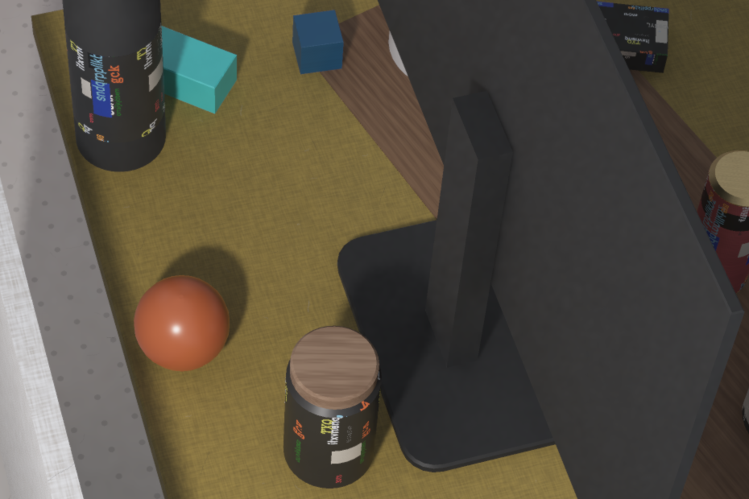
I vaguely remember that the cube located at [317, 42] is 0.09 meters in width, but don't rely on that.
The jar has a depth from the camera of 1.56 meters.
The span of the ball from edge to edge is 0.07 meters.
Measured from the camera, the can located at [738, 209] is 1.66 meters away.
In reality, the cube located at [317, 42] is 0.04 meters wide.
